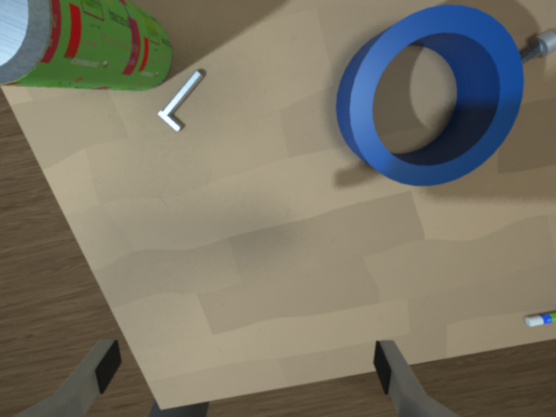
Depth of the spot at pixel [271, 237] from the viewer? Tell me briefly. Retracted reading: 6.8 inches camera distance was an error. It's roughly 10.7 inches from the lens.
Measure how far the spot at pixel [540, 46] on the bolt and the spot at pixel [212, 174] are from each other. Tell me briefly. Roughly 9.7 inches in a straight line.
